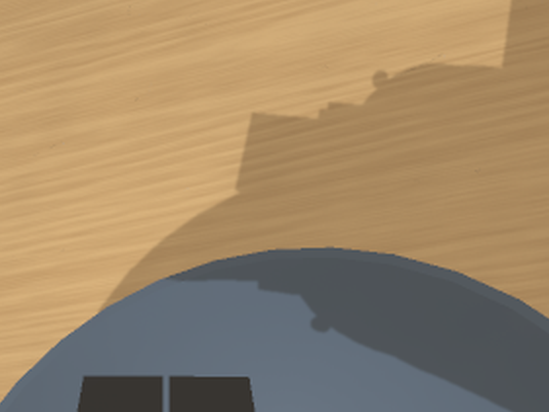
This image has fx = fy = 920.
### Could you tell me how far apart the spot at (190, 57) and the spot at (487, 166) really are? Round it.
0.13 meters

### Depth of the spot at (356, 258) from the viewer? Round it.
0.24 meters

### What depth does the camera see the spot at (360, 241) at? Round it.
0.32 meters

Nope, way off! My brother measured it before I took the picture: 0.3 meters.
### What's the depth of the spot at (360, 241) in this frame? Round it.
0.3 meters

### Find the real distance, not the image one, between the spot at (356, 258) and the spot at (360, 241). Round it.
0.08 meters

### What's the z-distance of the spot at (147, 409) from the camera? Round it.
0.12 meters

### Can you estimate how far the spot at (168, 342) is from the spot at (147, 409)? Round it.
0.13 meters

